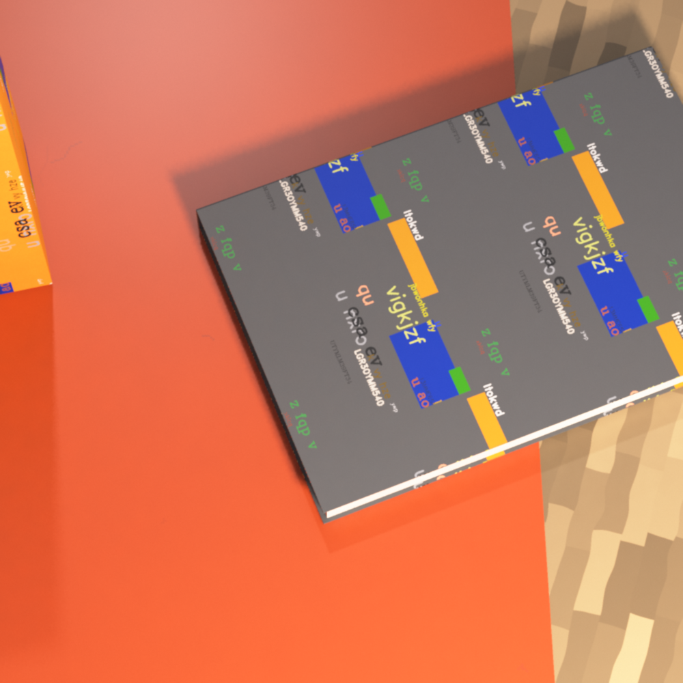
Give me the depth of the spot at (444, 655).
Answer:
About 80.4 centimeters from the camera.
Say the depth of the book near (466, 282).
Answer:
Roughly 84.5 centimeters.
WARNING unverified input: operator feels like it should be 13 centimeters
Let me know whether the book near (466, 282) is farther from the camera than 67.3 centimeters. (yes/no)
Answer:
Yes
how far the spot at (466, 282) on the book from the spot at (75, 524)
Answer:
approx 17.2 centimeters
